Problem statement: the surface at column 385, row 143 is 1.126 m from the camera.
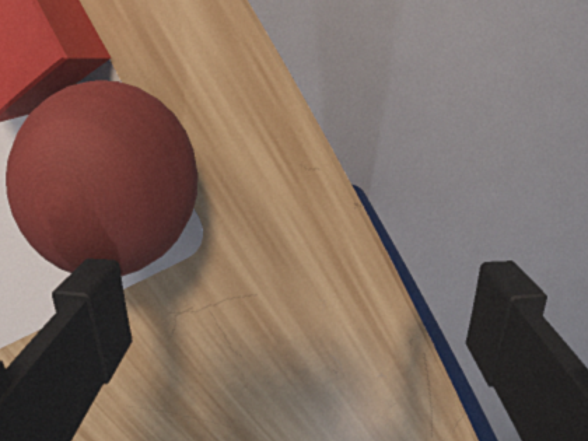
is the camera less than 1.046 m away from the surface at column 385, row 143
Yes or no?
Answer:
No.
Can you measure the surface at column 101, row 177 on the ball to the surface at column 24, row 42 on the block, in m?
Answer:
Roughly 0.056 m.
